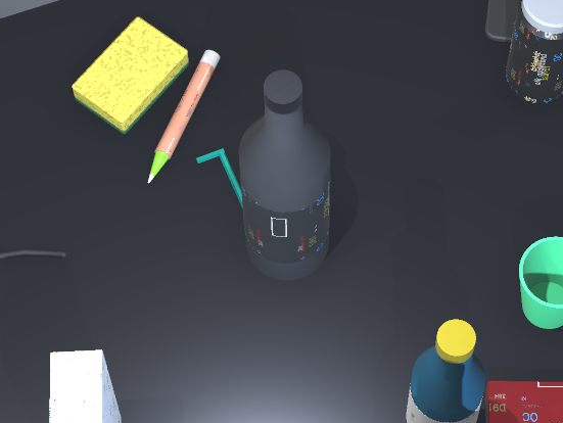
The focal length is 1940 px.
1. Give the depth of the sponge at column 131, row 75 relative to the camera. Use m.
About 1.81 m.
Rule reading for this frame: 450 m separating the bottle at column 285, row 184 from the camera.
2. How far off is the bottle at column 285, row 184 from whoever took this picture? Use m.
450 m can't be right. It looks like about 1.58 m.
